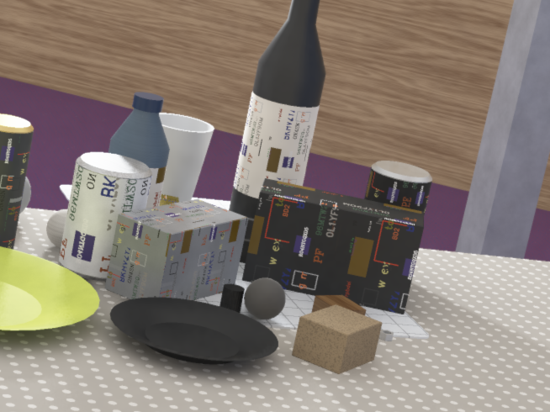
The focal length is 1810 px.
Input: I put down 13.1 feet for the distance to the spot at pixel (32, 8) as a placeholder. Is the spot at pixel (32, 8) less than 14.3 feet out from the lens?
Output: No
